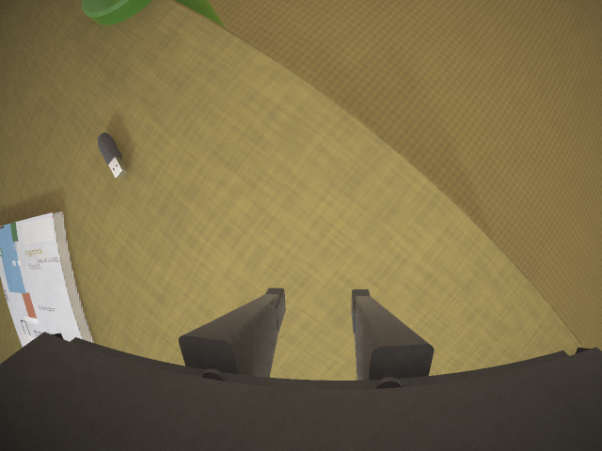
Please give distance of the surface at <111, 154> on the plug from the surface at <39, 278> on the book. 14.4 cm
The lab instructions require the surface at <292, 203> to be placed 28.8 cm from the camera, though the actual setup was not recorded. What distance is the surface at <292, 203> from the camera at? 16.8 cm
